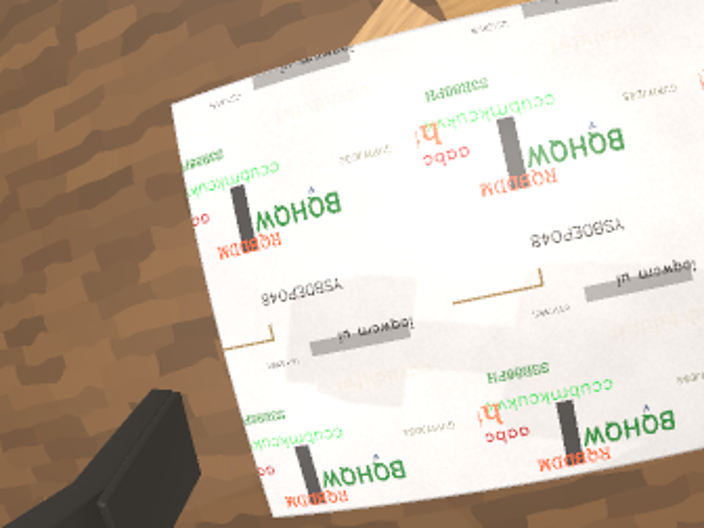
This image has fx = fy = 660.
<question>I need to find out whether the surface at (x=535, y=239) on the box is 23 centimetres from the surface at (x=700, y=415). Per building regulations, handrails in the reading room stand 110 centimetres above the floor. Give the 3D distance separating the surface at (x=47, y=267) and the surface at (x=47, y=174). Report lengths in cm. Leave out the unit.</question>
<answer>4.3</answer>
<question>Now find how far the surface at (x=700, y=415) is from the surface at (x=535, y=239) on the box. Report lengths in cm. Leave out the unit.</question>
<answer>5.7</answer>
